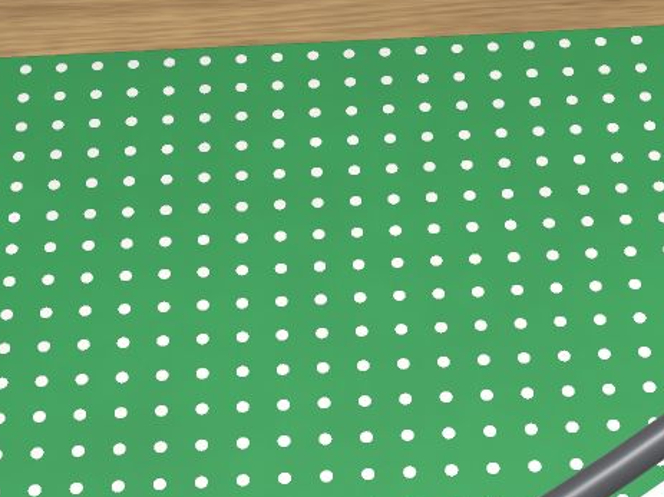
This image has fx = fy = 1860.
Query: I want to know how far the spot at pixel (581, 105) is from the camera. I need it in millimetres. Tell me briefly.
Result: The spot at pixel (581, 105) sits 656 millimetres from the camera.
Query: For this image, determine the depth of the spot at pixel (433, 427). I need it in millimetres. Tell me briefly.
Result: The depth at the spot at pixel (433, 427) is 588 millimetres.
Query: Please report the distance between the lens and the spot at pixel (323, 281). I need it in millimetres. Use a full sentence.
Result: The camera sees the spot at pixel (323, 281) at a depth of 620 millimetres.
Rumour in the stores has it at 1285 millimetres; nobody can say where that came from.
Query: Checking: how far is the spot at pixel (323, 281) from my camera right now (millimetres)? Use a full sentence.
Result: The camera sees the spot at pixel (323, 281) at a depth of 620 millimetres.
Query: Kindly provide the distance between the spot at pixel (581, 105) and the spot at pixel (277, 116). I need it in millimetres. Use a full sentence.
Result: Between the spot at pixel (581, 105) and the spot at pixel (277, 116), the distance is 107 millimetres.
